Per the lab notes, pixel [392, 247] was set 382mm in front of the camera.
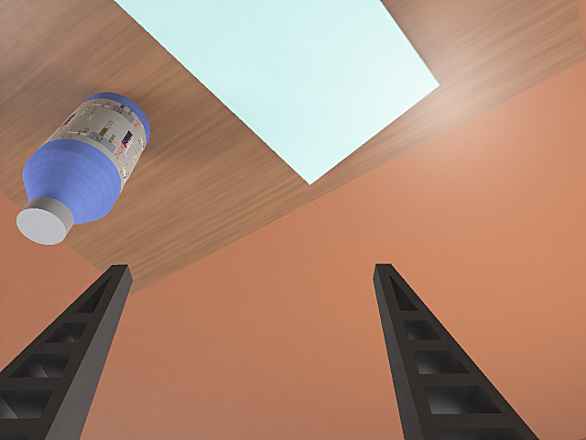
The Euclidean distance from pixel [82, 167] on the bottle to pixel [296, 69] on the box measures 138mm.
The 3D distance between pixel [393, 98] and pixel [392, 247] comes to 149mm.
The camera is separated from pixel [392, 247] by 382mm.
